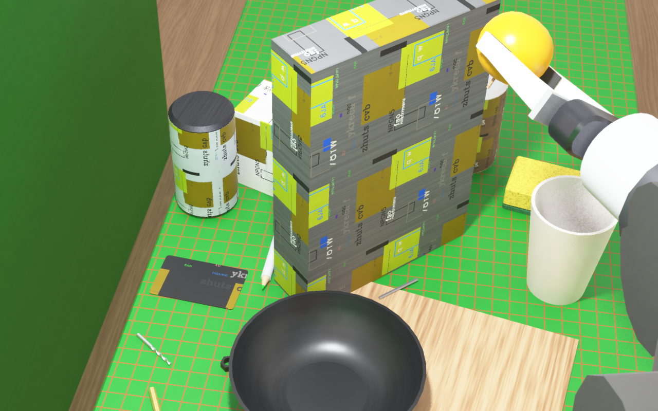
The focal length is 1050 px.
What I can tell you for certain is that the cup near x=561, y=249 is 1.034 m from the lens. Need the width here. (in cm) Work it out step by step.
Distance from the camera ~ 103.4 cm, as given
Edges: (529, 238), (607, 242)
Span in the image = sqrt((607 - 529)**2 + (242 - 238)**2) = 78 px
Real span = distance from the camera * span in the image / focal length = 103.4 * 78 / 1050 = 7.7 cm
